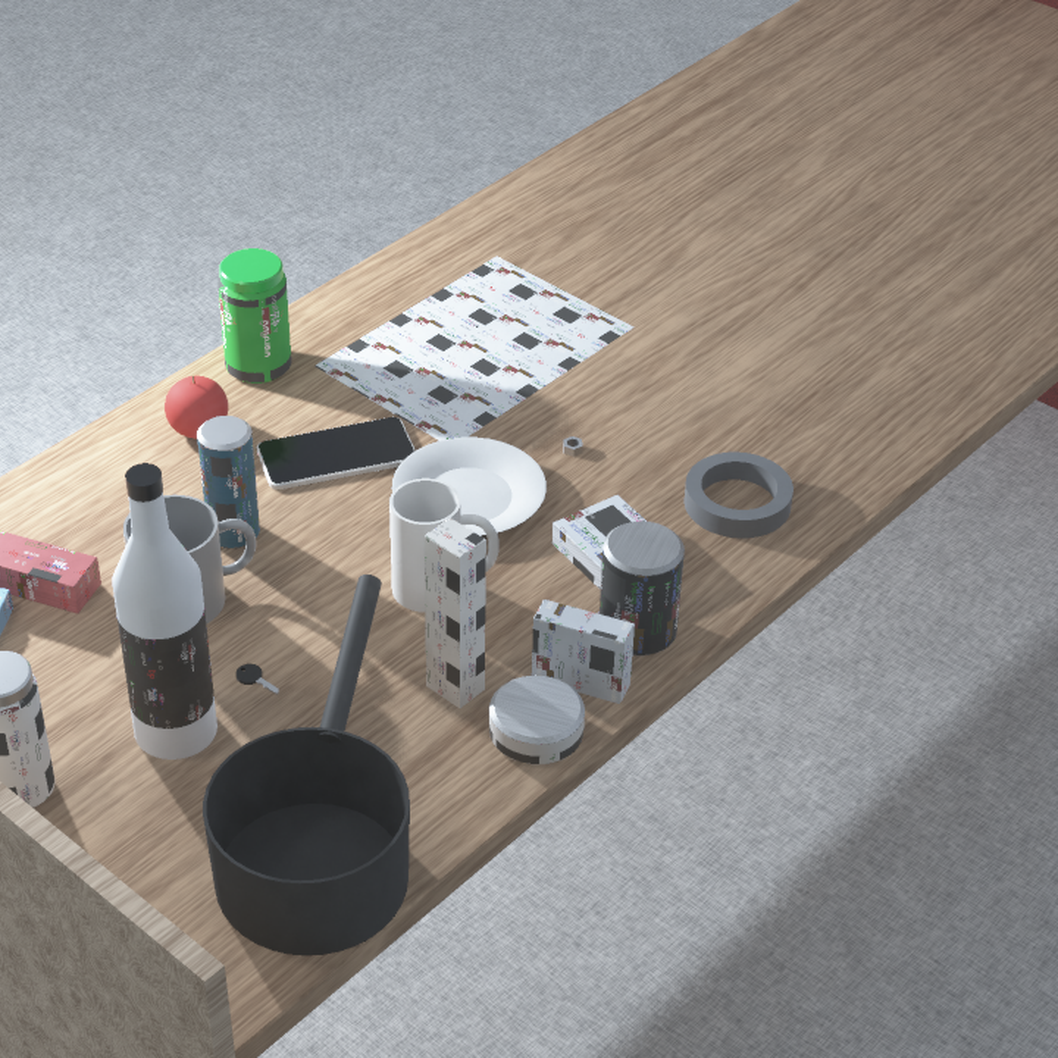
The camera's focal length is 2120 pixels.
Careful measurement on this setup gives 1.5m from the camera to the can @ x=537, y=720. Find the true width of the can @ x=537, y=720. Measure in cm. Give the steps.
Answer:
Depth ~ 150.0 cm (from the question)
Edge pixels: (490, 720), (584, 720)
Apparent span = 584 - 490 = 94 px
Real span = depth * apparent span / focal length = 150.0 * 94 / 2120 = 6.7 cm
